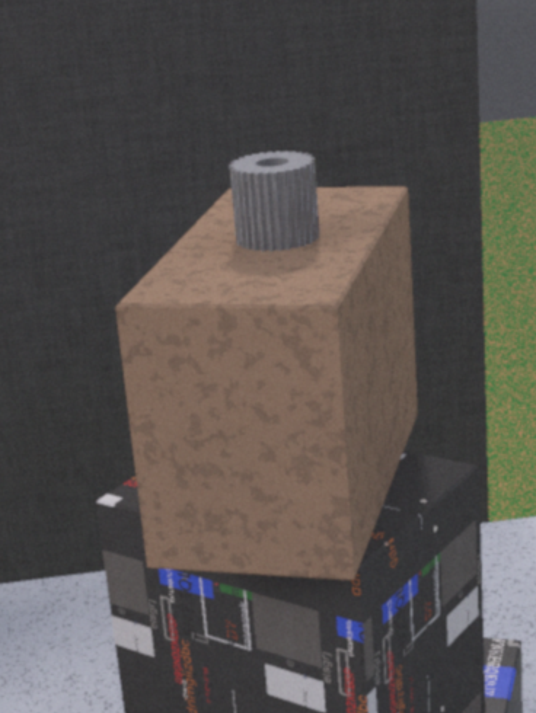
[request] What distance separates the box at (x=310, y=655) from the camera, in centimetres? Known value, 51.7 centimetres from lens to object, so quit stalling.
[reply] 51.7 centimetres.
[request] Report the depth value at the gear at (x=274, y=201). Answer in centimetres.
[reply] 49.7 centimetres.
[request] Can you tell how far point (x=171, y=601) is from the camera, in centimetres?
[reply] 54.8 centimetres.
